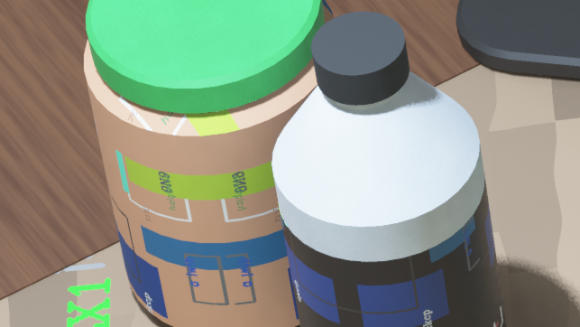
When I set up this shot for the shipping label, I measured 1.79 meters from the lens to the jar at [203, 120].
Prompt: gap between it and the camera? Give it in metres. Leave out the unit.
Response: 1.79

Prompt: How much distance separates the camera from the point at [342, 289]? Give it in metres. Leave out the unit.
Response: 1.76

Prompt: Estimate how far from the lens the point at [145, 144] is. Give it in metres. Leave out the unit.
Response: 1.8

